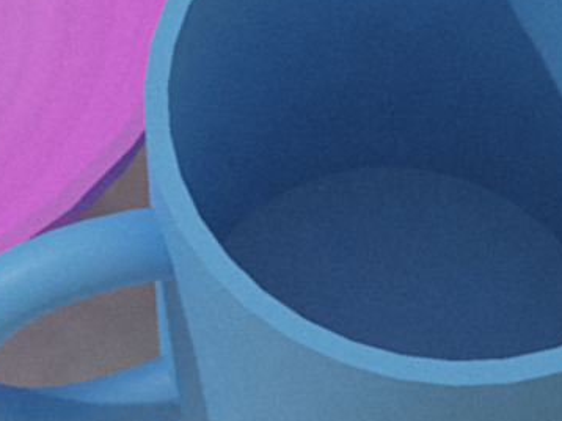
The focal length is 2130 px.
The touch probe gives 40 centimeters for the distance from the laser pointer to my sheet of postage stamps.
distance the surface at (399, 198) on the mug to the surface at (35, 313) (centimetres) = 11
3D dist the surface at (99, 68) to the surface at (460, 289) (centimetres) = 7
